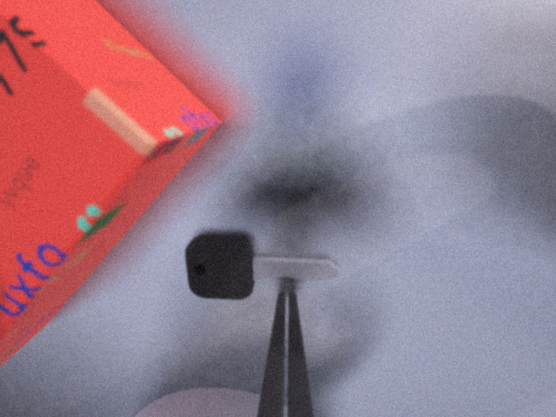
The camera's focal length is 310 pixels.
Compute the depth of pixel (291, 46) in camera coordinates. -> 74 mm
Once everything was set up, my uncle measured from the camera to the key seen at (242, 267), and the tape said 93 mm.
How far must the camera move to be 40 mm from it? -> 53 mm
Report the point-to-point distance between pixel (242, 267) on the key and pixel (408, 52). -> 72 mm
